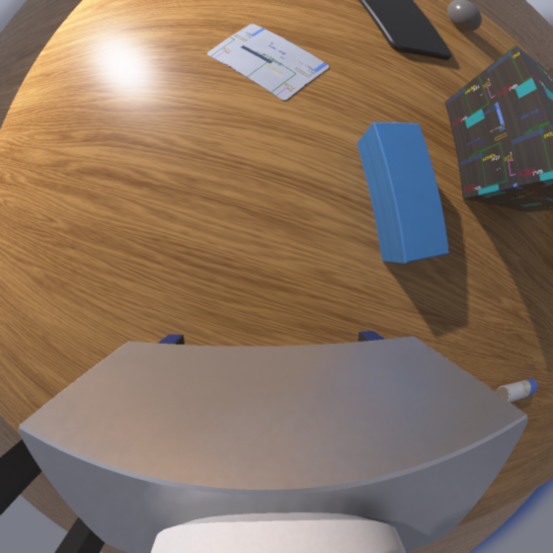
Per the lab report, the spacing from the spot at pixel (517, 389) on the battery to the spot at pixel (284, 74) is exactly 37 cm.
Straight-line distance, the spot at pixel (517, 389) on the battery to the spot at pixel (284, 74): 37 cm.
